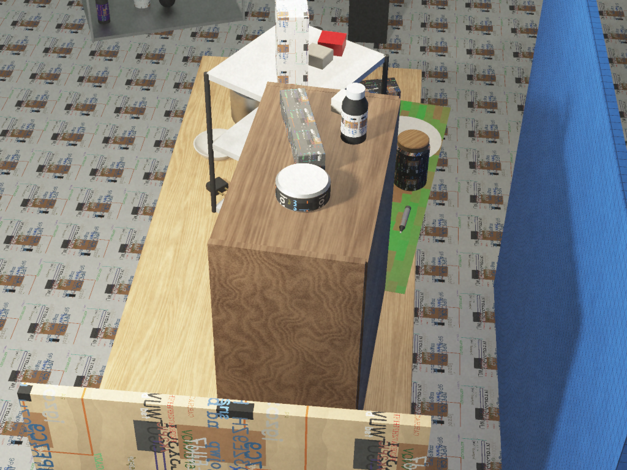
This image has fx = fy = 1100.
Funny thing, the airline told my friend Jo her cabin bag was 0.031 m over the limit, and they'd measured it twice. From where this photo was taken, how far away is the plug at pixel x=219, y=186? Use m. approximately 2.42 m
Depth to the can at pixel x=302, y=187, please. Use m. approximately 1.67 m
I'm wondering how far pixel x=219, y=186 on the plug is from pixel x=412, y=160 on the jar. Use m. approximately 0.43 m
